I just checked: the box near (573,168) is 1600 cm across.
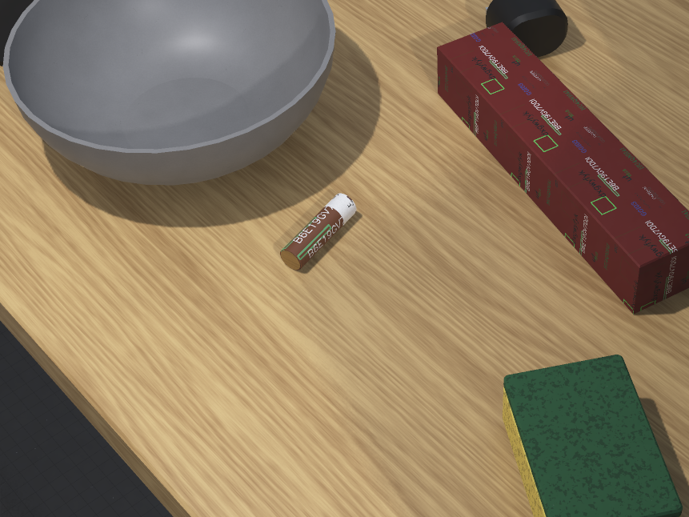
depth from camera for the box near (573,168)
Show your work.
1600 cm can't be right, so I'll go by the picture.
Physical size ≈ 5.5 cm
Endpoints: (531, 198), (608, 130)
Size in pixels = √((608 − 531)² + (198 − 130)²) = 103 px
Focal length ≈ 1410 px
Depth = focal length × physical size ÷ size in pixels = 1410 × 5.5 ÷ 103 = 75.3 cm
